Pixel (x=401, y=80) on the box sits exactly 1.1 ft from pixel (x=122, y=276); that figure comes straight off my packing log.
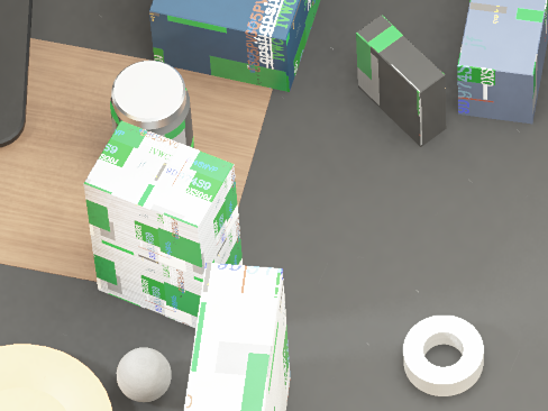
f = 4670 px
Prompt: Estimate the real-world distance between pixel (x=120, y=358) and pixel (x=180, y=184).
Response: 0.7 ft

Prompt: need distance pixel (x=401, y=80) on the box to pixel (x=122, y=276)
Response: 1.1 ft

